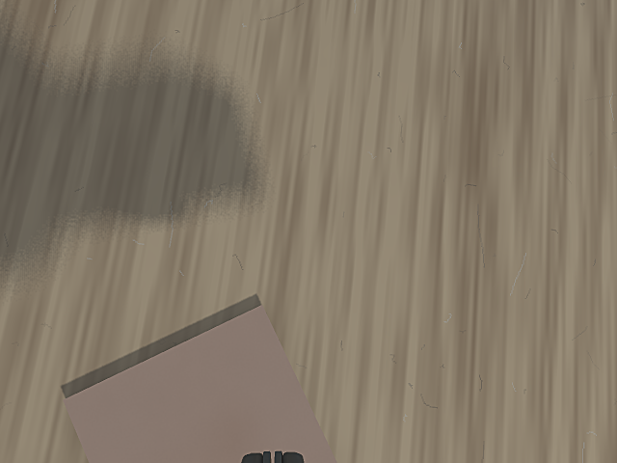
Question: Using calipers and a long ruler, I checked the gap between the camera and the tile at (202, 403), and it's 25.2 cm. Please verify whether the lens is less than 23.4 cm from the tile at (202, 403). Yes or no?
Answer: No

